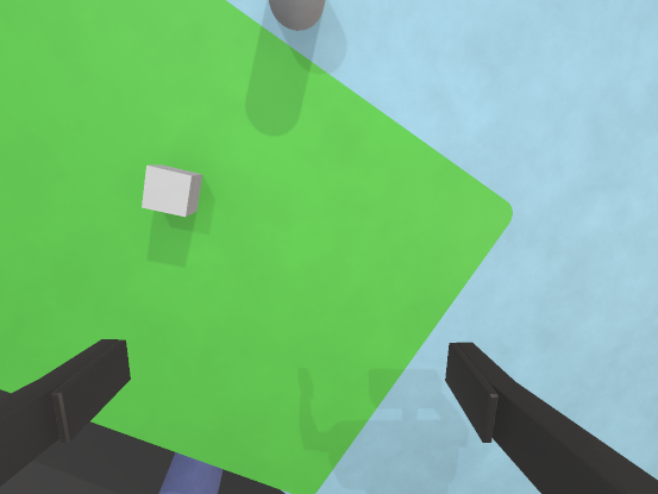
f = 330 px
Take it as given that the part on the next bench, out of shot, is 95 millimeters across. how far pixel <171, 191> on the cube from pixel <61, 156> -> Going straight from pixel <171, 191> on the cube to pixel <61, 156> covers 104 millimeters.
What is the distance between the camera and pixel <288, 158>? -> Seen from the camera, pixel <288, 158> lies at a depth of 294 millimeters.
